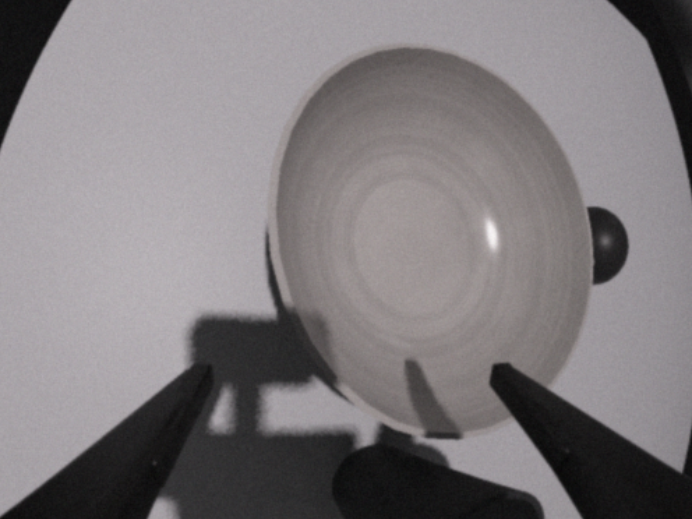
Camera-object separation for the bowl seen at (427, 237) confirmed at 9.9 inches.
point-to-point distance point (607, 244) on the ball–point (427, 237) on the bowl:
6 inches.
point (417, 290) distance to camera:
9.6 inches.
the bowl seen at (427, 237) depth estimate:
9.9 inches.
